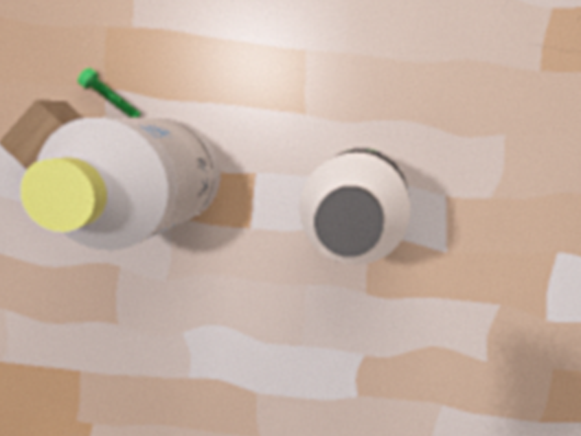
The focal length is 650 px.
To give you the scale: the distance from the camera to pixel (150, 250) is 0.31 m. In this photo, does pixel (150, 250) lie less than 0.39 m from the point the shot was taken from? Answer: yes
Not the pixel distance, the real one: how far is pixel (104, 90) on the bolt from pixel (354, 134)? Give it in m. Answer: roughly 0.106 m
